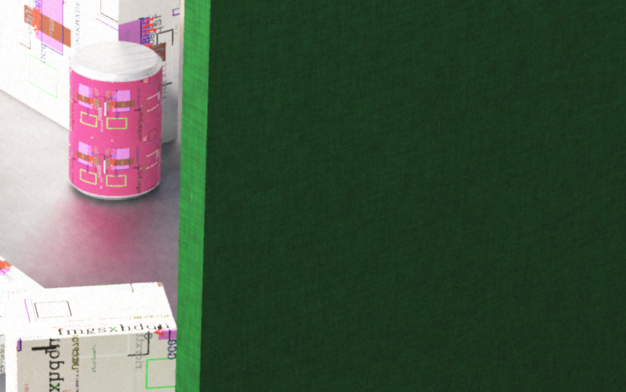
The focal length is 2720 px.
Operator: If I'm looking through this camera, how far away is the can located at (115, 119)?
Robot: 2.15 meters
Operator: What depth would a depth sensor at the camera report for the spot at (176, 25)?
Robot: 2.24 meters
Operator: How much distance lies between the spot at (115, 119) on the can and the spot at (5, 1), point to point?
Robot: 0.23 meters
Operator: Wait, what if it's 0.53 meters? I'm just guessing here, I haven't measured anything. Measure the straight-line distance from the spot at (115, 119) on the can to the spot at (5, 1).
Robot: 0.23 meters
